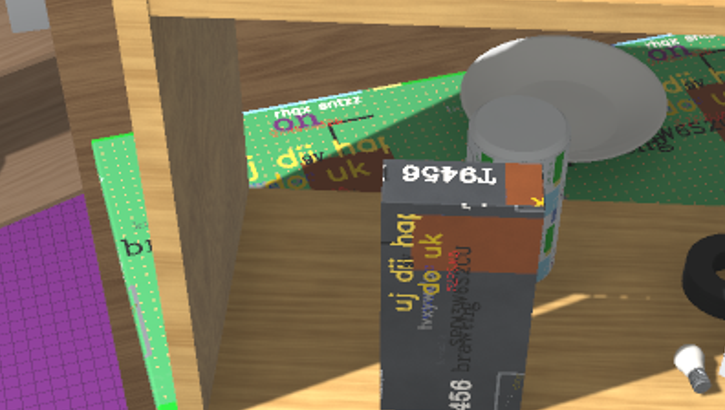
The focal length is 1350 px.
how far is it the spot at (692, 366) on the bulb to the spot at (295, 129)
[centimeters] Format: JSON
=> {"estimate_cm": 38.7}
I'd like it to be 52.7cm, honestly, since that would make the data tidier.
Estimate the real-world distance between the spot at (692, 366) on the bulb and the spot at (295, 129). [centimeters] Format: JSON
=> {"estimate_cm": 38.7}
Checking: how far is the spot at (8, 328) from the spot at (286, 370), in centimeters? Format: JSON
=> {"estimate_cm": 129.3}
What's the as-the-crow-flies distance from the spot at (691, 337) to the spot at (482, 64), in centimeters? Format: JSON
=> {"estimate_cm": 32.1}
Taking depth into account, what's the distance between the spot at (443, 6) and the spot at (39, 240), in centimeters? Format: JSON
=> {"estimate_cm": 169.1}
